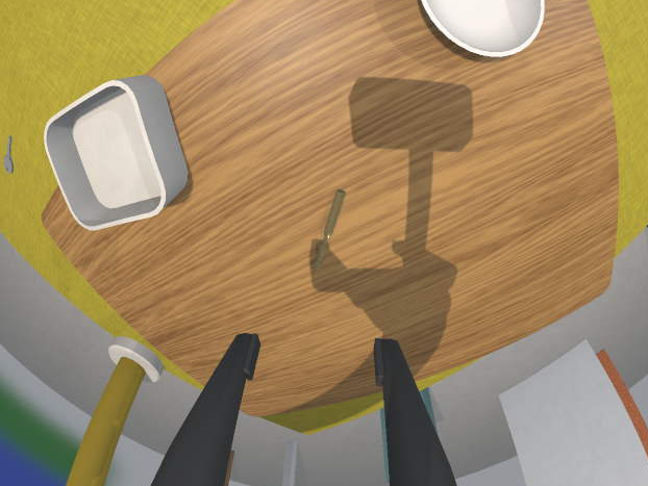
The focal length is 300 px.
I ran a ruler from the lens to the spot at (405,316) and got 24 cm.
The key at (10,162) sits 17 cm from the camera.
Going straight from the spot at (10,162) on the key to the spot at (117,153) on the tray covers 16.1 cm.
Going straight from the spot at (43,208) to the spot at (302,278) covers 26.3 cm.
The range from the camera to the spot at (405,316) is 24 cm.
